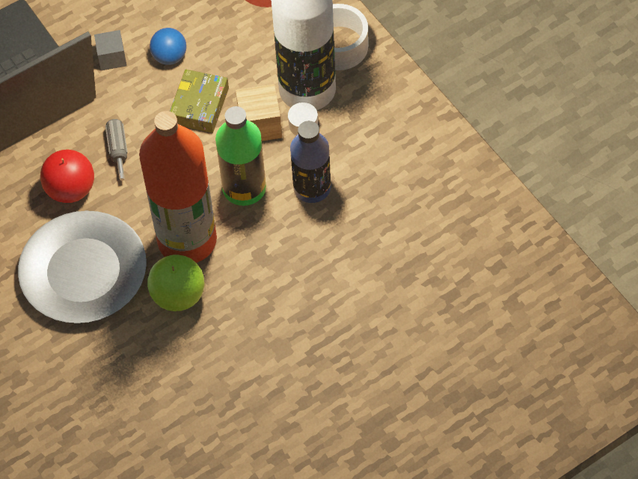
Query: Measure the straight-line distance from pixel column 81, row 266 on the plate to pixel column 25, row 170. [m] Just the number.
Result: 0.2
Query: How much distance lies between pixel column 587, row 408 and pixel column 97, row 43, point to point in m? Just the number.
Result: 0.94
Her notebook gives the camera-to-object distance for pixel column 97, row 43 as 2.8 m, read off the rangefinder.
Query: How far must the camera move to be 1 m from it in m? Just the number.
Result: 1.8
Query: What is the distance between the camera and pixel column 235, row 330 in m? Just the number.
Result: 2.59
